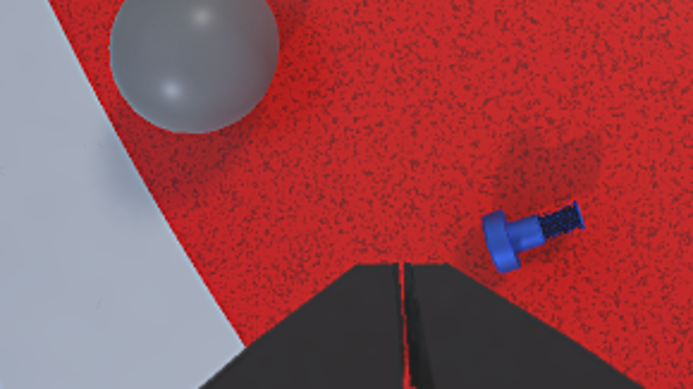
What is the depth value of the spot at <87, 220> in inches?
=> 11.6
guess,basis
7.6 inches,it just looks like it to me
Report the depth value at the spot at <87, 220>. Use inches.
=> 11.6
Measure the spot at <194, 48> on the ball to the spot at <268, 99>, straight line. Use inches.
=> 2.4
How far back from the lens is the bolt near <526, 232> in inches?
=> 8.3
